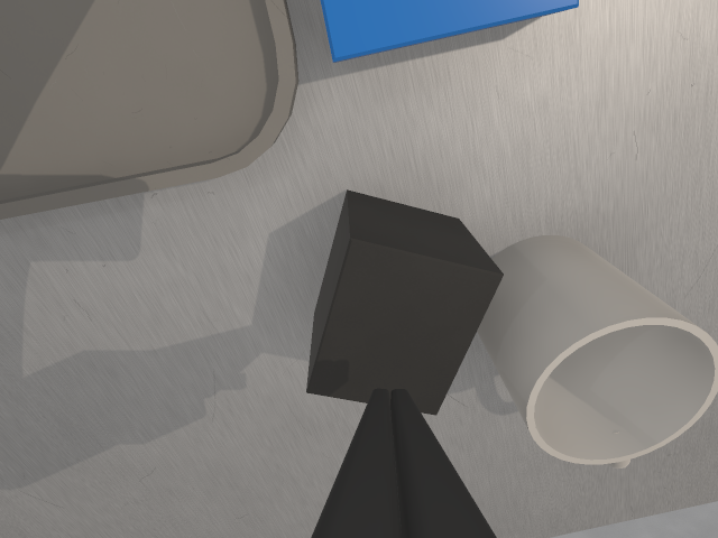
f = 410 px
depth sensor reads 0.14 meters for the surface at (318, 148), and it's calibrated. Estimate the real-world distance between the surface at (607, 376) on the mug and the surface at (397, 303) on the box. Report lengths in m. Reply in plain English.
The vector from the surface at (607, 376) on the mug to the surface at (397, 303) on the box has a length of 0.1 meters.

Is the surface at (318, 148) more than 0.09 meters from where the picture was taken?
Yes

